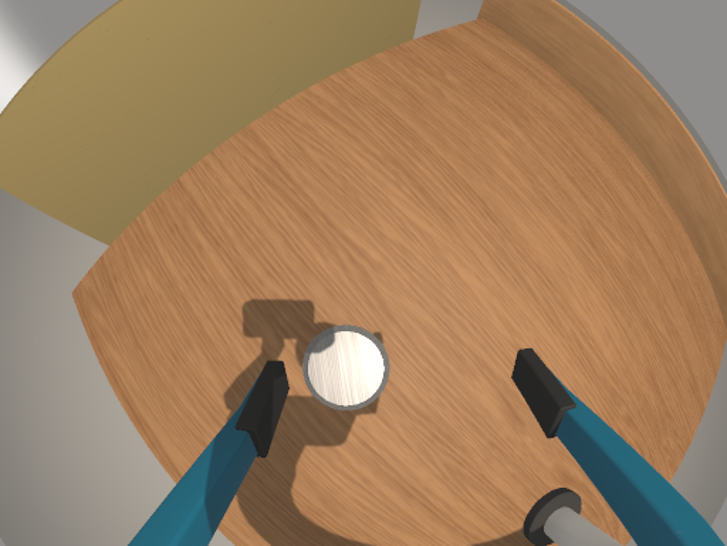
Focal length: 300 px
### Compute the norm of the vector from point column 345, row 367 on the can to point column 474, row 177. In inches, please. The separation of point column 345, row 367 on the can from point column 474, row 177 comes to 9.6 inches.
9.6 inches.

